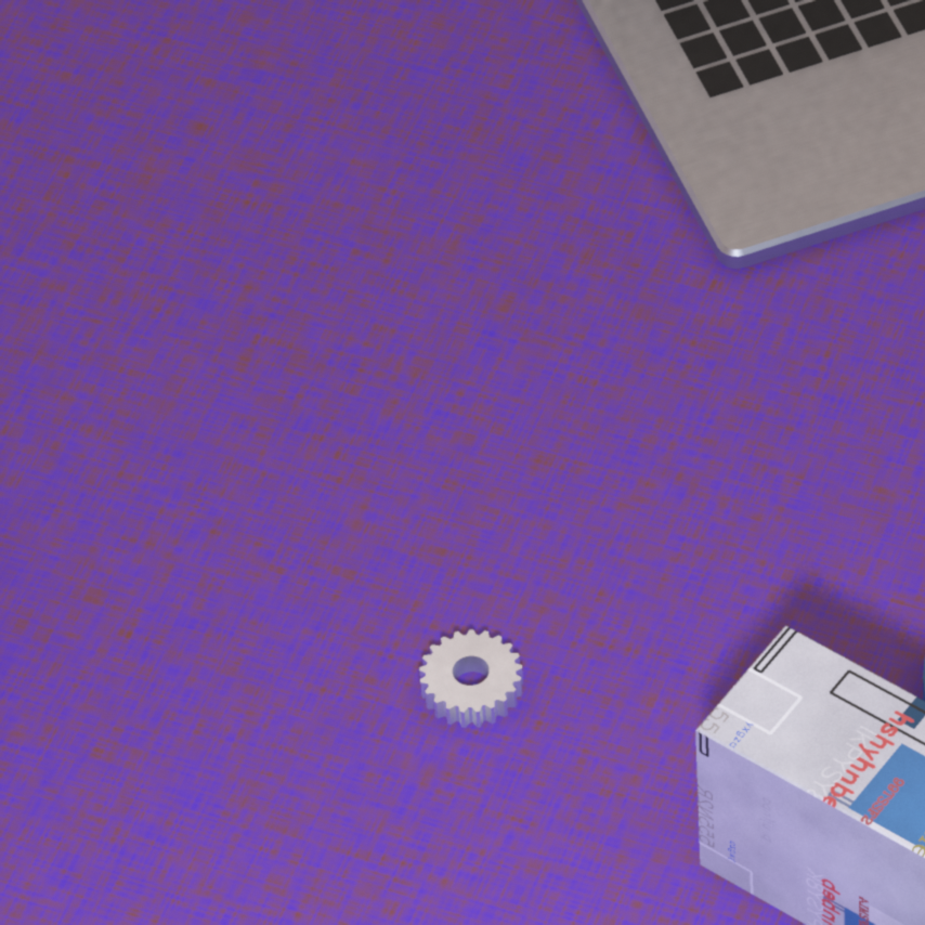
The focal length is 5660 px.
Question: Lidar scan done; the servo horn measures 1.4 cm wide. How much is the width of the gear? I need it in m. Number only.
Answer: 0.04

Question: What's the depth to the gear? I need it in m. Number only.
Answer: 2.29

